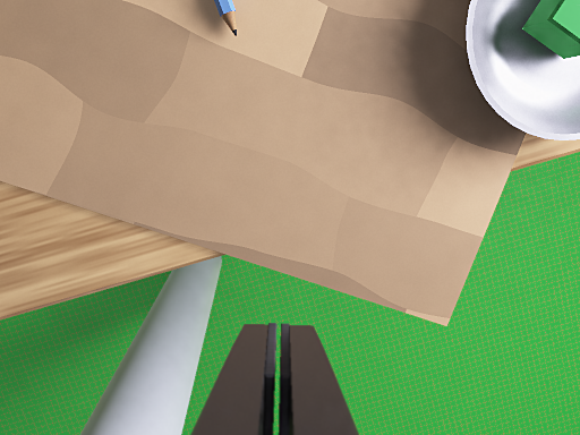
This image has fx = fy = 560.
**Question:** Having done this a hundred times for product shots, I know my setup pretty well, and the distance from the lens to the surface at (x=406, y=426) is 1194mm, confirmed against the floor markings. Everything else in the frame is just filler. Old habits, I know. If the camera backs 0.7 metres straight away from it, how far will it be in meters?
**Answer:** 1.894 metres

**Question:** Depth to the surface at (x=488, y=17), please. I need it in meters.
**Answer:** 0.247 metres

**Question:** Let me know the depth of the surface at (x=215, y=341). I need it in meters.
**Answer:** 1.136 metres

